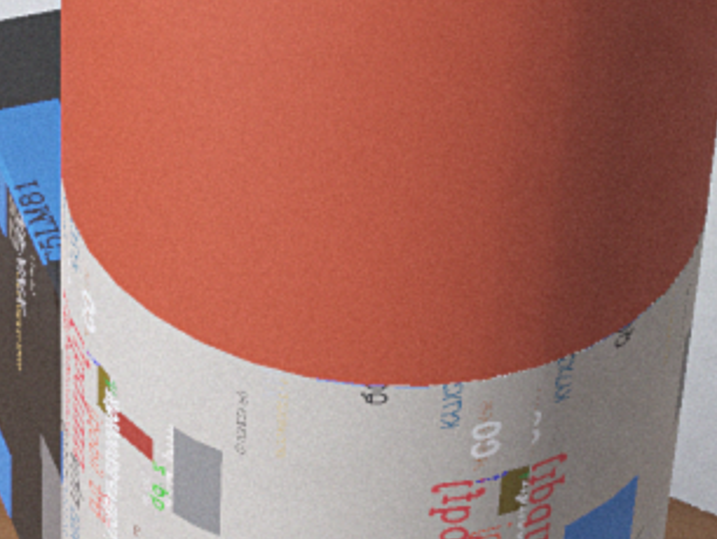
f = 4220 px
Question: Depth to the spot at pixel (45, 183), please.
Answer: 682 millimeters

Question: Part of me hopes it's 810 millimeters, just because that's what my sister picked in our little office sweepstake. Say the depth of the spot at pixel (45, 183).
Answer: 682 millimeters

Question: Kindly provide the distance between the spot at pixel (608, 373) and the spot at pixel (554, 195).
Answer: 38 millimeters

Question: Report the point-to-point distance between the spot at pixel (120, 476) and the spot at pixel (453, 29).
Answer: 102 millimeters

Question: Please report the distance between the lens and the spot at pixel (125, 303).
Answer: 552 millimeters

